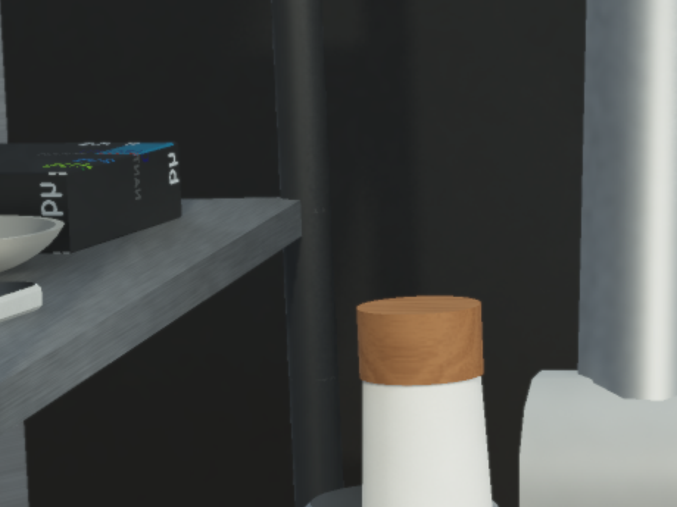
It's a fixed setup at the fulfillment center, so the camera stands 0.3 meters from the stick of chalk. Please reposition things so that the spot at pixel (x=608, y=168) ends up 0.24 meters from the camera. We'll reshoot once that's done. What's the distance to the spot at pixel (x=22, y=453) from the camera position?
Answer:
4 meters
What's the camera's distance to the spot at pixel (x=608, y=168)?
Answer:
1.33 meters
